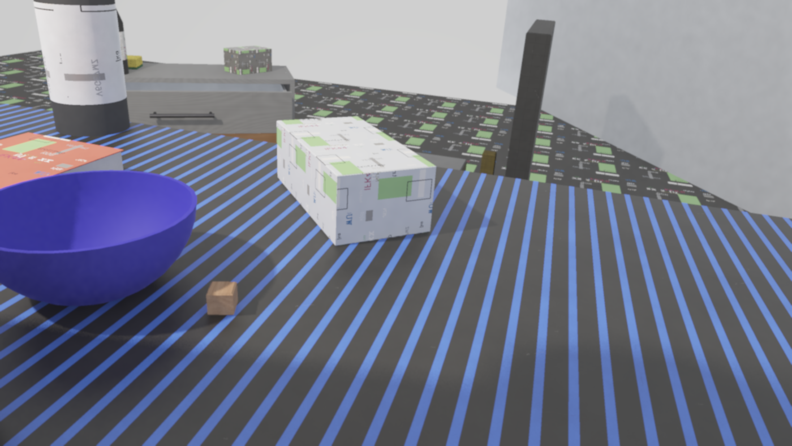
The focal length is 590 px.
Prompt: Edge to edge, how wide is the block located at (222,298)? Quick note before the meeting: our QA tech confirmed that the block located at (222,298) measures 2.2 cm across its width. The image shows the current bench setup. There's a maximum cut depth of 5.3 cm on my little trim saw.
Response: 2.2 cm.

